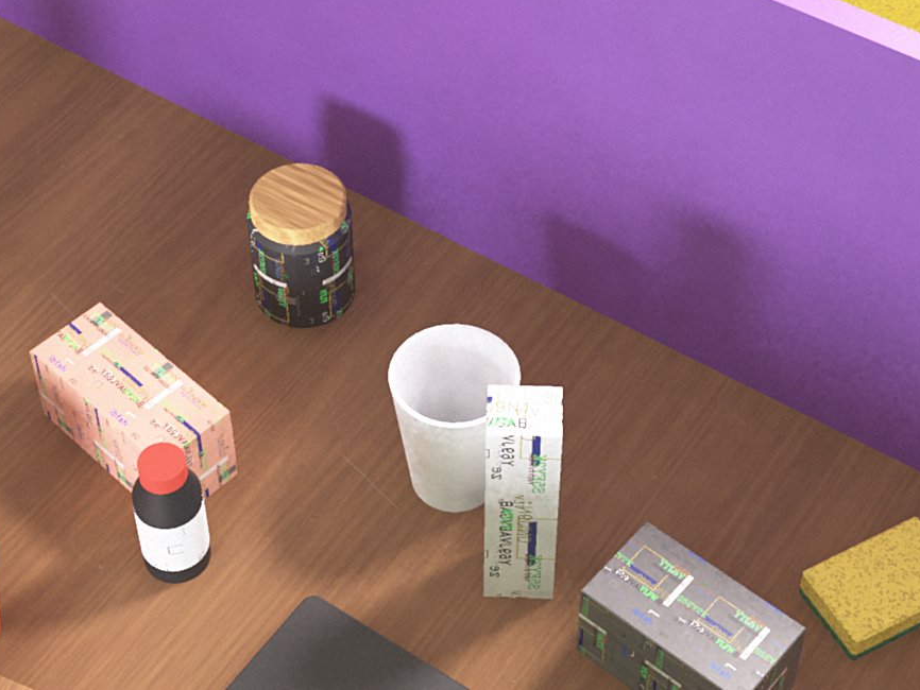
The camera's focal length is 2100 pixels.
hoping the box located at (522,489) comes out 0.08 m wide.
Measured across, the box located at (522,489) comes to 0.04 m.
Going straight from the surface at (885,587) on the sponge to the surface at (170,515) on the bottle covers 0.45 m.
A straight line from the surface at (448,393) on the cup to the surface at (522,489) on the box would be 0.15 m long.
